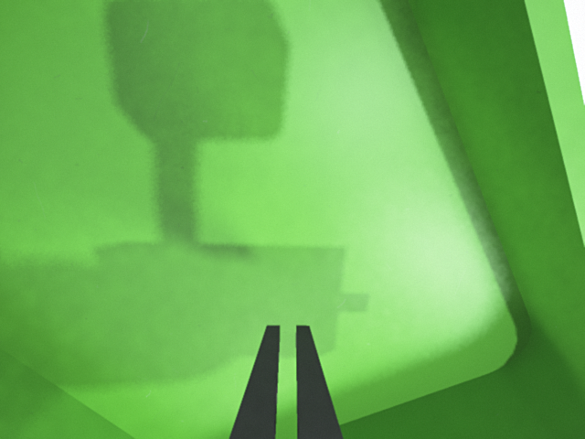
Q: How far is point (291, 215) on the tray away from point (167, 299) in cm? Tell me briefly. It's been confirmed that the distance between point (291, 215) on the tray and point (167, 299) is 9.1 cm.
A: I get 9.1 cm.
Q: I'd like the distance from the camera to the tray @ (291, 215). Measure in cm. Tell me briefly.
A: The depth is 13.7 cm.
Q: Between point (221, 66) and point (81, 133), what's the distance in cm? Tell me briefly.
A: It comes to 7 cm.
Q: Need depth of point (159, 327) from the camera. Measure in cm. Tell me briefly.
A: 17.1 cm from the camera.
